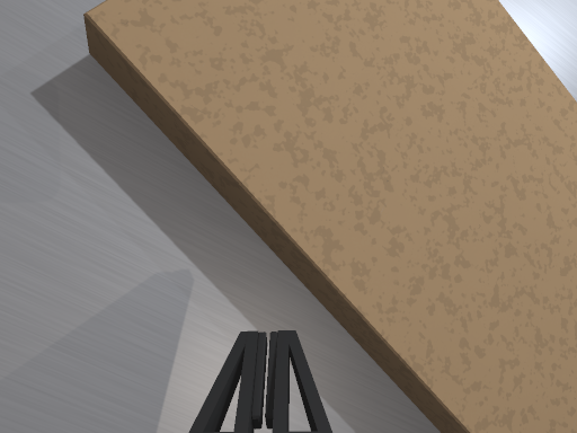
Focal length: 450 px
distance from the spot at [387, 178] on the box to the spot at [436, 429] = 0.115 meters.
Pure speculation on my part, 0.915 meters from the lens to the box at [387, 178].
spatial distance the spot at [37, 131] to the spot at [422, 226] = 0.151 meters.
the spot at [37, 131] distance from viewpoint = 0.164 meters.
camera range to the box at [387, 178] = 0.179 meters.
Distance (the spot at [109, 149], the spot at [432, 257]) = 0.133 meters.
